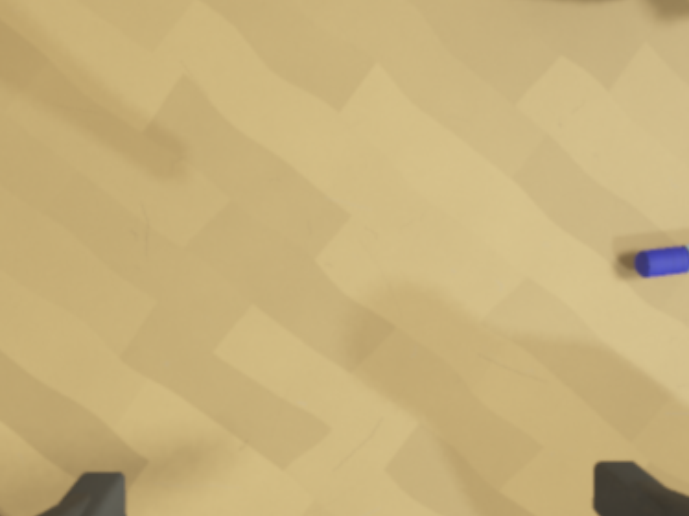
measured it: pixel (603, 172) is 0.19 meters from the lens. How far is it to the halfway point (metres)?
0.095 meters
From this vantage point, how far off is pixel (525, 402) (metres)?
~0.193 meters
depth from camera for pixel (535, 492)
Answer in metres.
~0.195 meters
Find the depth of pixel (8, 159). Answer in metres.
~0.175 meters
